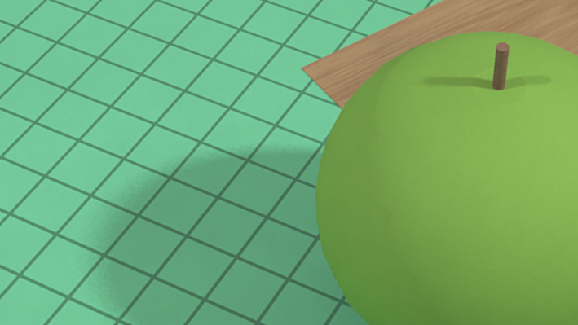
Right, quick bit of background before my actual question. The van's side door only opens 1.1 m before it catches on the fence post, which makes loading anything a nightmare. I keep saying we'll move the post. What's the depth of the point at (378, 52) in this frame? 0.354 m.
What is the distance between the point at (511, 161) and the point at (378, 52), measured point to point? 0.122 m.
